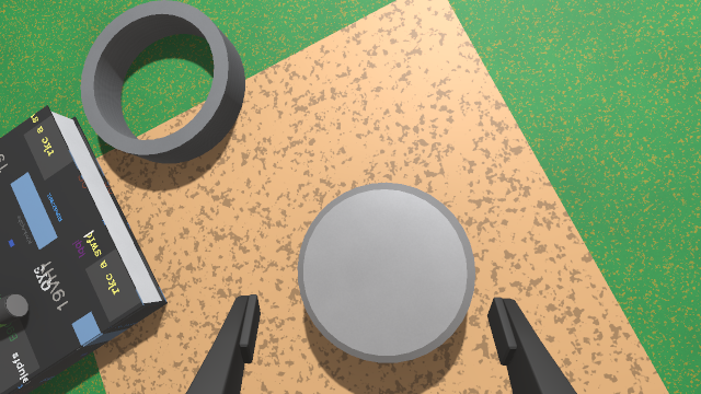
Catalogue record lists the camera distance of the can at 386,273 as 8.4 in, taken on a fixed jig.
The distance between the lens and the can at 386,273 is 8.4 in.
